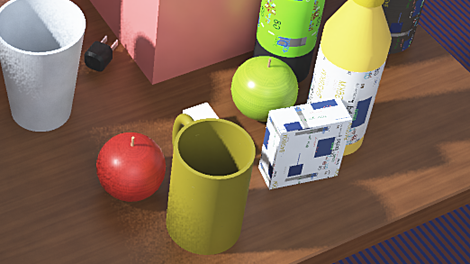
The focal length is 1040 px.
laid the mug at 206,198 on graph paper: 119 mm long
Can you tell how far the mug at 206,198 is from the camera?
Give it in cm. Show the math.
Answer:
Real size = 11.9 cm (given)
Endpoints: (198, 253), (217, 118)
Size in the image = √((217 - 198)² + (253 - 118)²) = 136 px
Depth = focal length · real size / size in the image = 1040 · 11.9 / 136 = 91.0 cm
